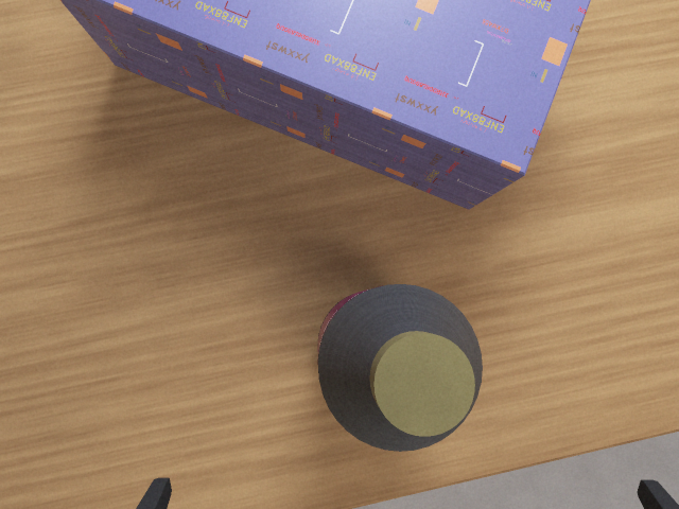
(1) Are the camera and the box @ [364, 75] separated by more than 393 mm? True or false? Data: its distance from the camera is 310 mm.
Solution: false
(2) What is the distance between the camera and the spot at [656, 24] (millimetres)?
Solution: 444 mm
